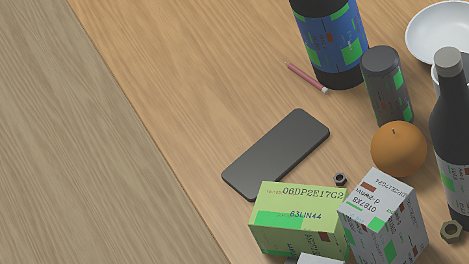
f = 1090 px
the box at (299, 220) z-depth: 4.5 ft
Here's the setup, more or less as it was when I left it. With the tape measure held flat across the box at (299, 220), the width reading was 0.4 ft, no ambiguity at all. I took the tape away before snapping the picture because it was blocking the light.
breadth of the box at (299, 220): 0.4 ft
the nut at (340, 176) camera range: 4.9 ft
